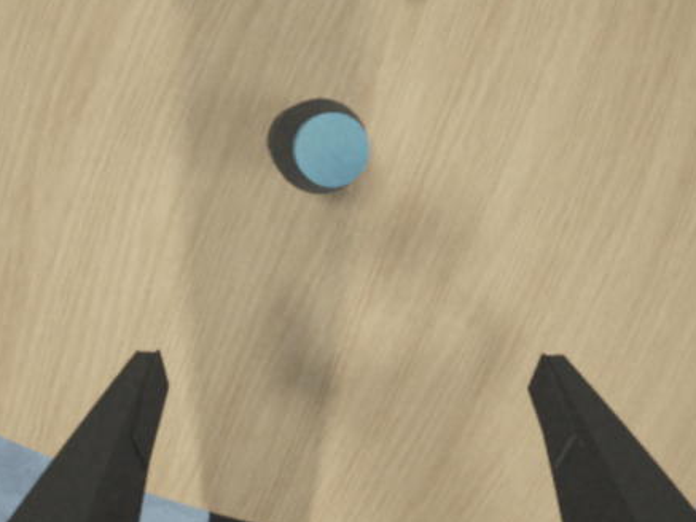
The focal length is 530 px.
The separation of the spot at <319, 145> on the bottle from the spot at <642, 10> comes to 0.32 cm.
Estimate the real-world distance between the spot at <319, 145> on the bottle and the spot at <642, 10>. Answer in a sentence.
That 0.32 cm doesn't fit this picture. I'd estimate 0.319 m.
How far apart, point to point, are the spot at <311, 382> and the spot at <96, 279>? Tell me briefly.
Straight line: 0.163 m.
